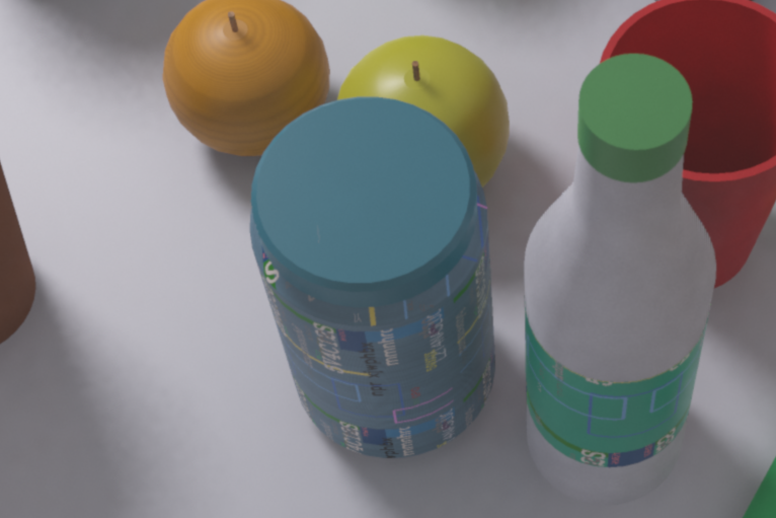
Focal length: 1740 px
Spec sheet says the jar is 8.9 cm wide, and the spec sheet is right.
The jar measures 8.9 cm across.
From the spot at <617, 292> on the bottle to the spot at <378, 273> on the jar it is 9.2 cm.
